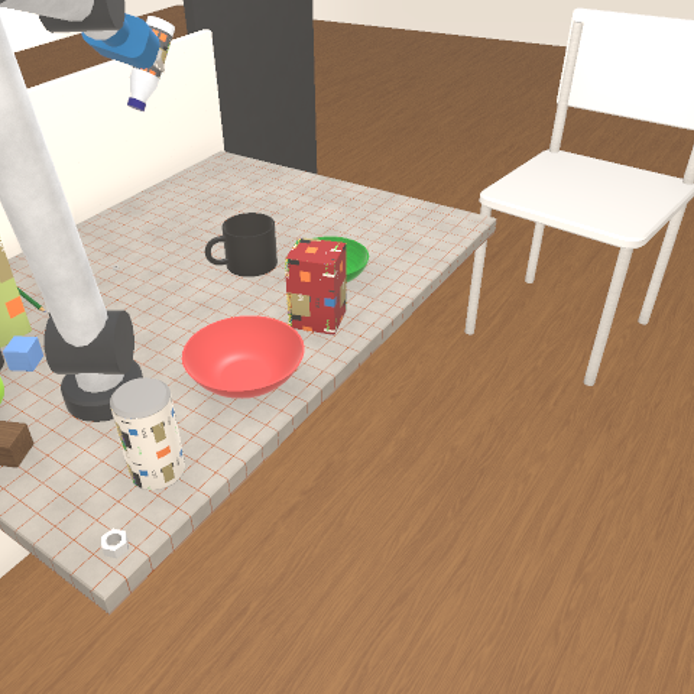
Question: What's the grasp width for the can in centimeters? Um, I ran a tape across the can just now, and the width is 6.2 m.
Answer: 6.2 m can't be right. It looks like about 6.2 centimeters.

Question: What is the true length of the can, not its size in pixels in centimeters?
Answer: 13.2 centimeters.

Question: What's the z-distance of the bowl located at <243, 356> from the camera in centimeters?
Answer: 98.2 centimeters.

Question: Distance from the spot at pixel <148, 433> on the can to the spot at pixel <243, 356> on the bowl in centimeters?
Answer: 27.1 centimeters.

